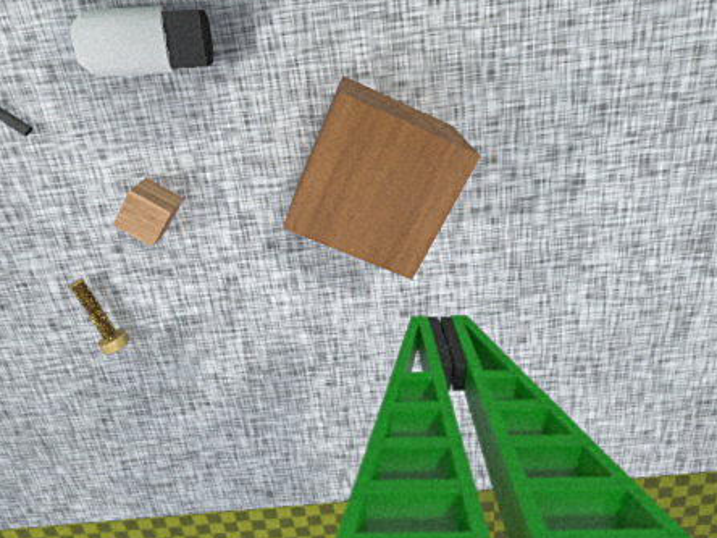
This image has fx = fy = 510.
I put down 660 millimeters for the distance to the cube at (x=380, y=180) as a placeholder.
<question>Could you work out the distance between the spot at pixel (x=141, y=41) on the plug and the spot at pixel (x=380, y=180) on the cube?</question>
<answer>116 millimeters</answer>
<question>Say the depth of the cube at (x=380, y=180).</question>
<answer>192 millimeters</answer>
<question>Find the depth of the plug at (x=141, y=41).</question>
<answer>205 millimeters</answer>
